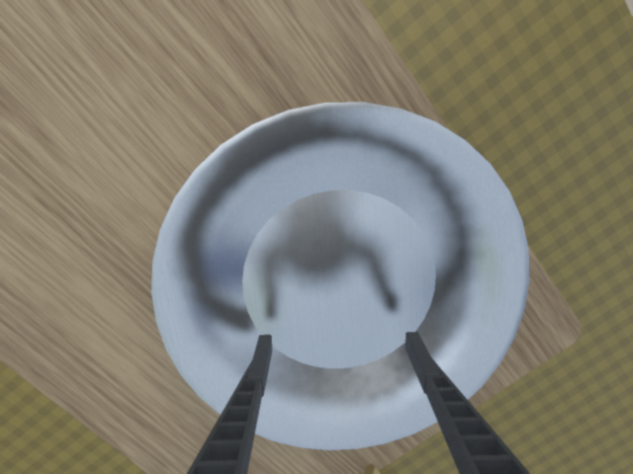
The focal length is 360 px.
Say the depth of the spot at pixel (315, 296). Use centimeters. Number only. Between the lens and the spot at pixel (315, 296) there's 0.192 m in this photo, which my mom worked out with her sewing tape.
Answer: 19.2
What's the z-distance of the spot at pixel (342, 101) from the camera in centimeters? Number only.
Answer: 16.9
